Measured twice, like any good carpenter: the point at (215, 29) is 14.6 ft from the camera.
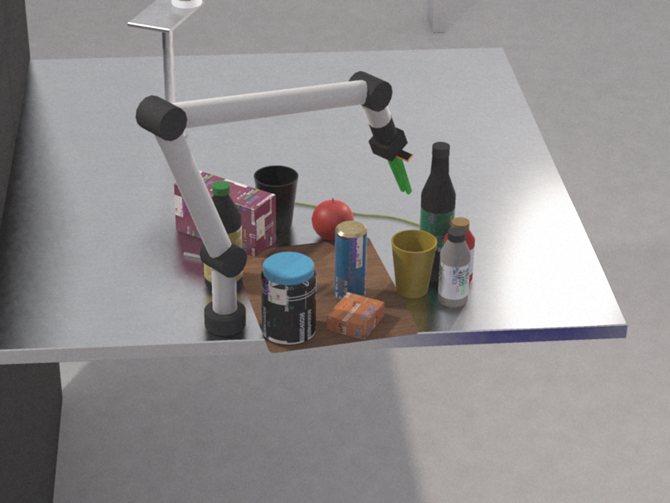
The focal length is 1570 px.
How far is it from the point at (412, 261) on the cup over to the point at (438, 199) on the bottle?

0.3 ft

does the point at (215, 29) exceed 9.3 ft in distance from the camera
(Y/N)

Y

